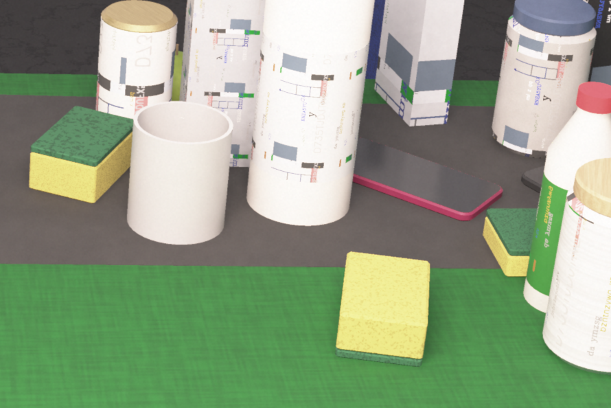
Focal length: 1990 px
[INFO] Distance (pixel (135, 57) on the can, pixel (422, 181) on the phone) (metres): 0.27
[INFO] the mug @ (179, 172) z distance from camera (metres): 1.58
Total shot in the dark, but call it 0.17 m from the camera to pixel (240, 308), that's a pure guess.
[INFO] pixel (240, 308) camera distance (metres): 1.53
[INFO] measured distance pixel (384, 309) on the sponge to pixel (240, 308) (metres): 0.12
